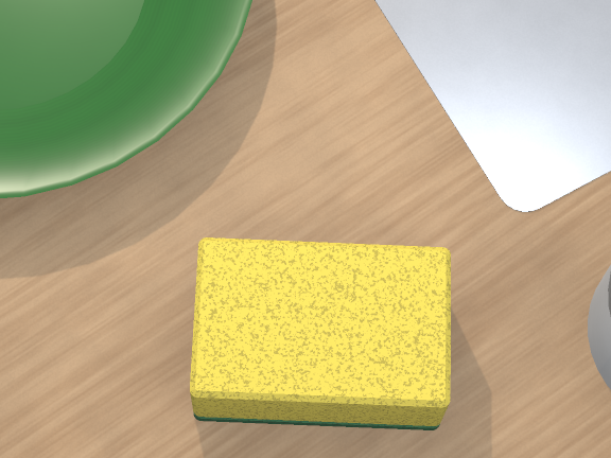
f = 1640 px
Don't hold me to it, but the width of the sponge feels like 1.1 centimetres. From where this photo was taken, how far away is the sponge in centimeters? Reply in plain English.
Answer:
It's roughly 58.5 centimetres from the lens.
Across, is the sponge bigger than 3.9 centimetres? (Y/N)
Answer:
Y
